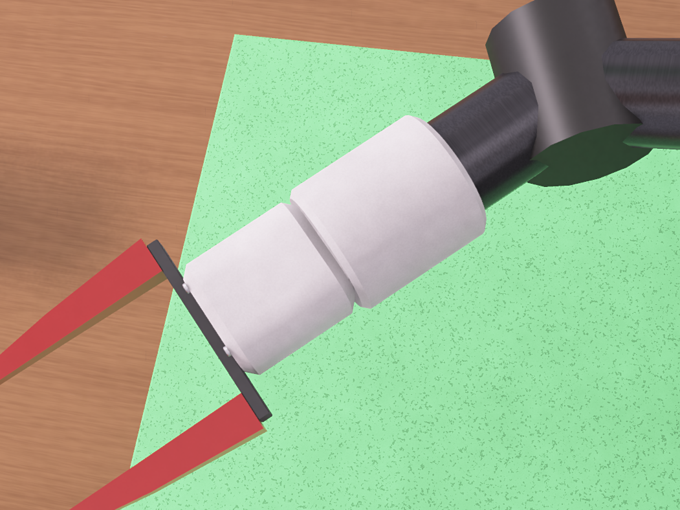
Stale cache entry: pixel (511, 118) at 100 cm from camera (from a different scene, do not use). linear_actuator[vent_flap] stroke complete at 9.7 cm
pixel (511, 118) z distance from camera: 48 cm
